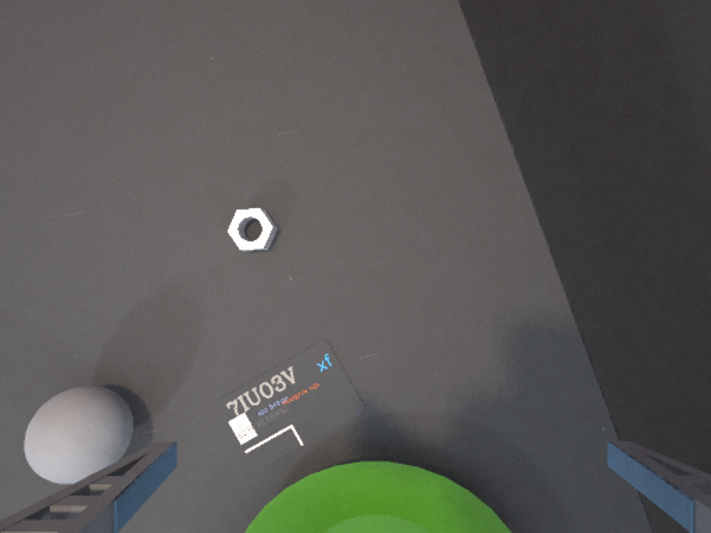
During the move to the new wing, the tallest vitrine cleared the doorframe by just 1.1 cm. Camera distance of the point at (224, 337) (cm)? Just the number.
28.5

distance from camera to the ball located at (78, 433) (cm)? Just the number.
23.8

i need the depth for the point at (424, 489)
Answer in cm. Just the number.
26.2

